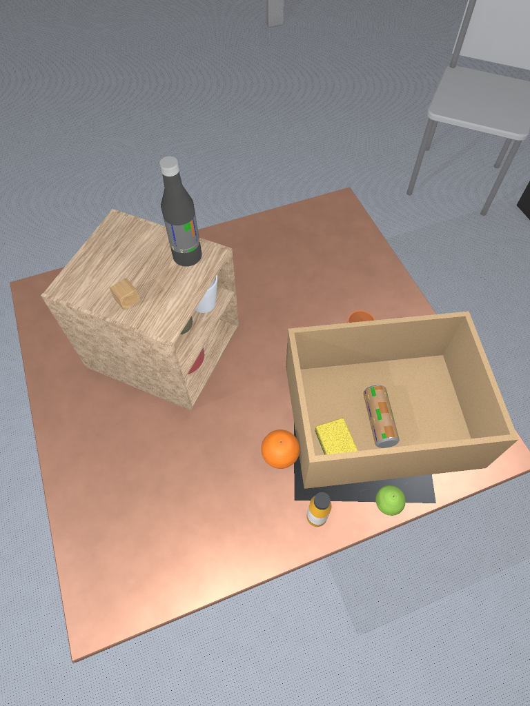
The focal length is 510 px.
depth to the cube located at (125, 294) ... 960 millimeters
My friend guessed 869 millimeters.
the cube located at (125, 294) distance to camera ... 960 millimeters
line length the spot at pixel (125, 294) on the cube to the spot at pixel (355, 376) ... 574 millimeters
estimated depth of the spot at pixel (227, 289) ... 1186 millimeters
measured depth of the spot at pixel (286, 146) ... 2846 millimeters
